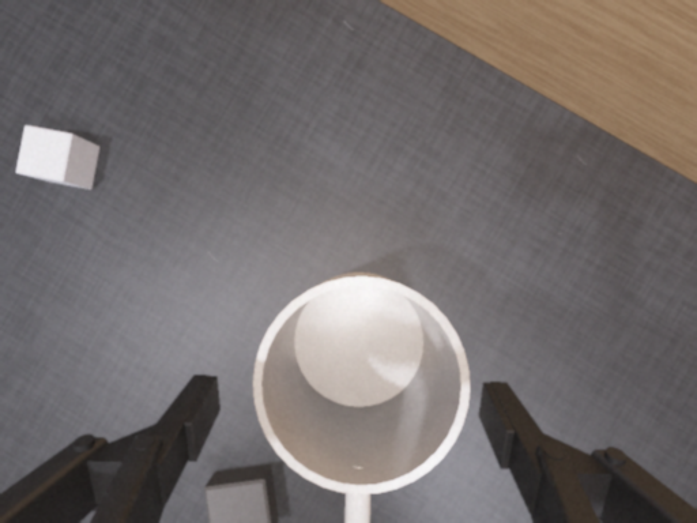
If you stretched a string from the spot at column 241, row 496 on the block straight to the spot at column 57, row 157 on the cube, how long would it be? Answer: A straight line from the spot at column 241, row 496 on the block to the spot at column 57, row 157 on the cube would be 20.3 centimeters long.
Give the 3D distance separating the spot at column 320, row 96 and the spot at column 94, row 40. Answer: The vector from the spot at column 320, row 96 to the spot at column 94, row 40 has a length of 13.6 centimeters.
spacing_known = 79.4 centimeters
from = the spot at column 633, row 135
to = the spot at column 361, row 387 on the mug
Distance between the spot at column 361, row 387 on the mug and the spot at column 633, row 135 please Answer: A string stretched from the spot at column 361, row 387 on the mug to the spot at column 633, row 135 would measure 79.4 centimeters.
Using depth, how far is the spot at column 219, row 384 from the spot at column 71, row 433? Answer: The Euclidean distance from the spot at column 219, row 384 to the spot at column 71, row 433 measures 9.1 centimeters.
